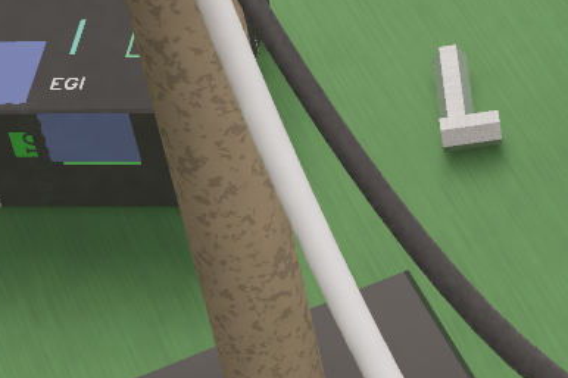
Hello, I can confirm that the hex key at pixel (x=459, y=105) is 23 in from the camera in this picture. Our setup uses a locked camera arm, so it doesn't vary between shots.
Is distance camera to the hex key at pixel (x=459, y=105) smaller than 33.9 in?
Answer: Yes
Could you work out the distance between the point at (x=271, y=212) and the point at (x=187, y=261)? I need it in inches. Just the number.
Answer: 4.6
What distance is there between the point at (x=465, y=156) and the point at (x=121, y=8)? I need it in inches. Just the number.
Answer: 3.4
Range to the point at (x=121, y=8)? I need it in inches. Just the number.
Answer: 23.3
